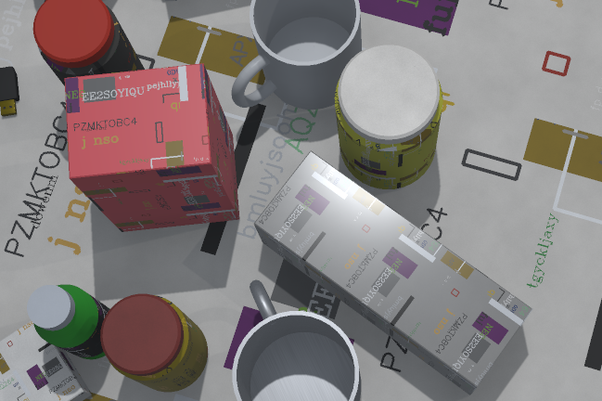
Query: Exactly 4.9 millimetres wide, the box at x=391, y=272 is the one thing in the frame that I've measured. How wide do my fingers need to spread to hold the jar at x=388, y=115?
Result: 74 millimetres.
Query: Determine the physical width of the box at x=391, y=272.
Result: That 4.9 millimetres doesn't fit this picture. I'd estimate 79 millimetres.
